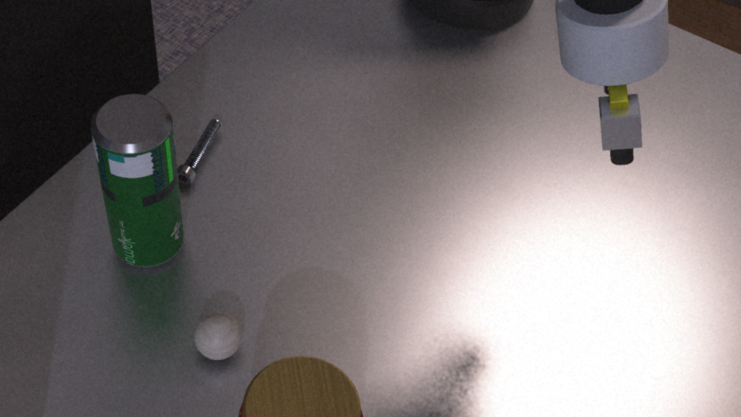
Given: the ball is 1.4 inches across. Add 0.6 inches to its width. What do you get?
2 inches
